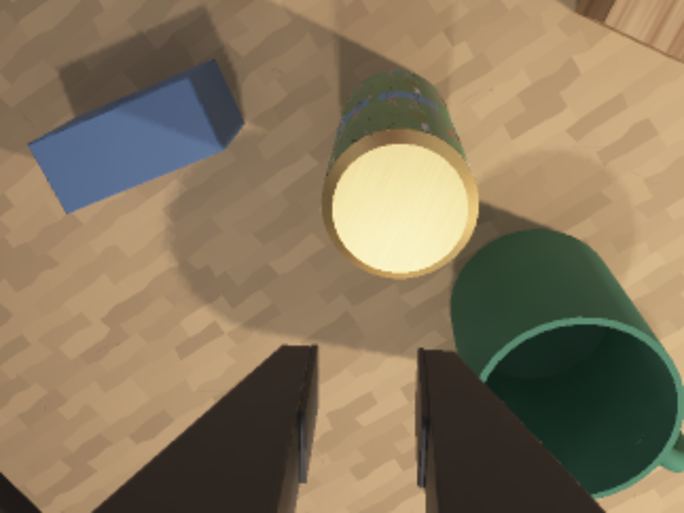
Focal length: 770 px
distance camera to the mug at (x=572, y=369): 42 cm
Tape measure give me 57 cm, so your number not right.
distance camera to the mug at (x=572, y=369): 57 cm
